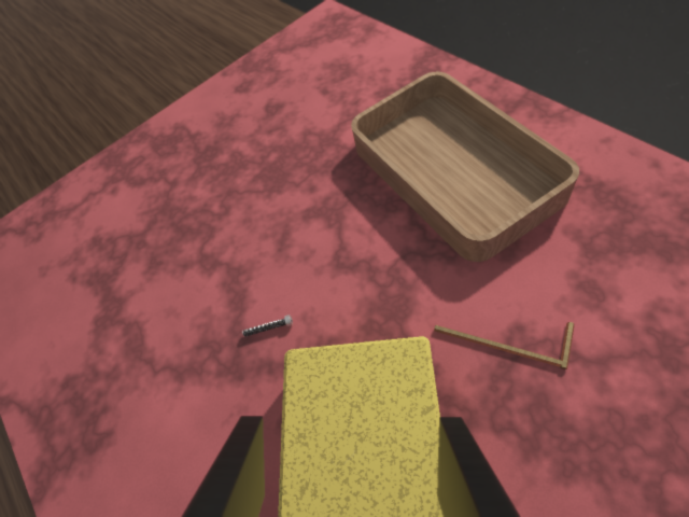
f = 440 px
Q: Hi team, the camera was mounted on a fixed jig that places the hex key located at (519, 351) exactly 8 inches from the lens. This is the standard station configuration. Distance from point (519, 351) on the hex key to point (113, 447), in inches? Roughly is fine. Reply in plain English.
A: The straight-line distance between point (519, 351) on the hex key and point (113, 447) is 8 inches.
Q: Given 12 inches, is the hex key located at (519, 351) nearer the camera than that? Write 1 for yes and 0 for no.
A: 1
